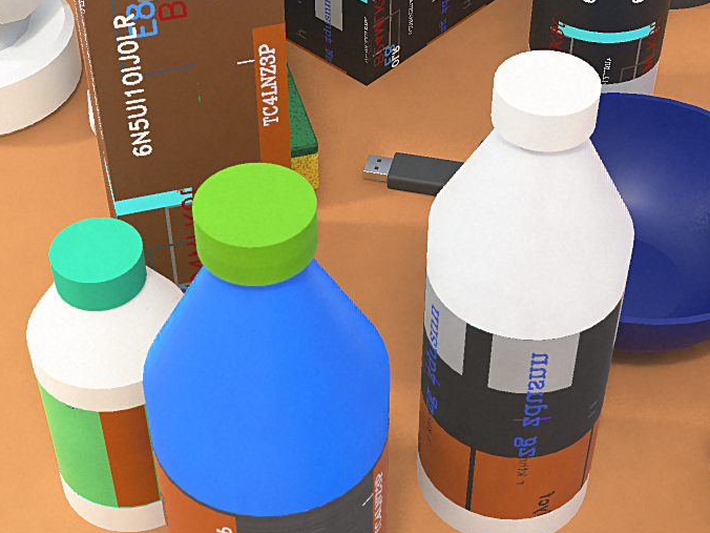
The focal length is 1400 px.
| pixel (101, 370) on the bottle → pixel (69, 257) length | 0.038 meters |
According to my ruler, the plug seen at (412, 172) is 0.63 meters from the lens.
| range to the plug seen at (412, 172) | 0.63 meters |
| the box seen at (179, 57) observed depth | 0.464 meters |
